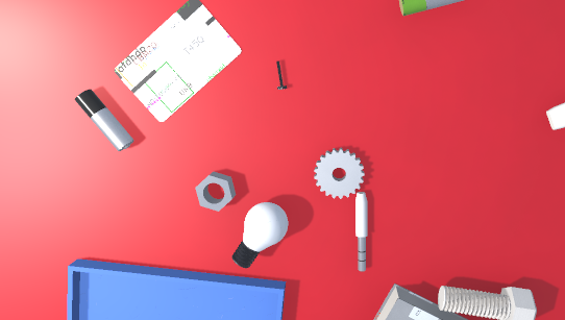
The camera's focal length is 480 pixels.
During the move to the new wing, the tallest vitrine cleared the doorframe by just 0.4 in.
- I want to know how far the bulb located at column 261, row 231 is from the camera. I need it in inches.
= 14.1
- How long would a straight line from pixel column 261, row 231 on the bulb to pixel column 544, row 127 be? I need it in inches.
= 9.1
